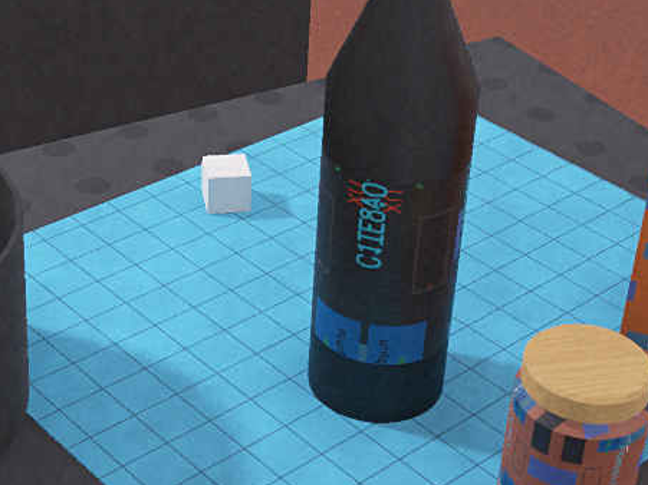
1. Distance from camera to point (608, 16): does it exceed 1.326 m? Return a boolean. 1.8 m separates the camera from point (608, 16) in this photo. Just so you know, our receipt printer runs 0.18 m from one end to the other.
true
